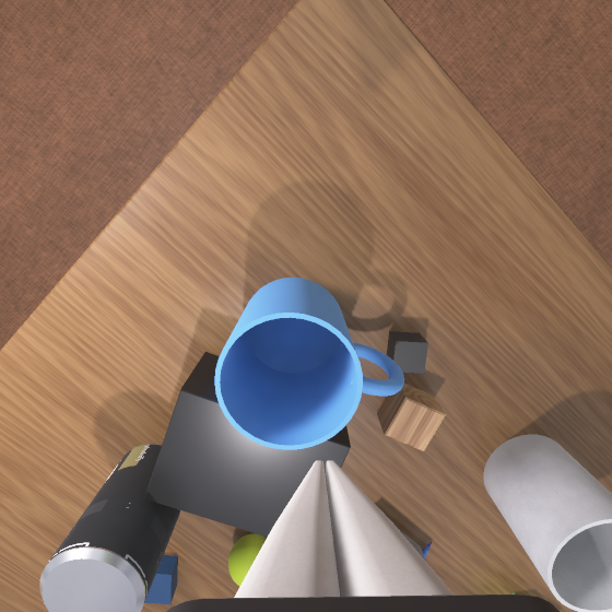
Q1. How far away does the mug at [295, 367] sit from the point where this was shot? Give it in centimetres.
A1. 35

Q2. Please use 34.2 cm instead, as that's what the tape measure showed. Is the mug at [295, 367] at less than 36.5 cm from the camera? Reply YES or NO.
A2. YES

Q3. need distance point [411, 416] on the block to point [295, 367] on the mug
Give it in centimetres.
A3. 9.8

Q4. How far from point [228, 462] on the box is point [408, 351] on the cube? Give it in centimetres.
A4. 15.3

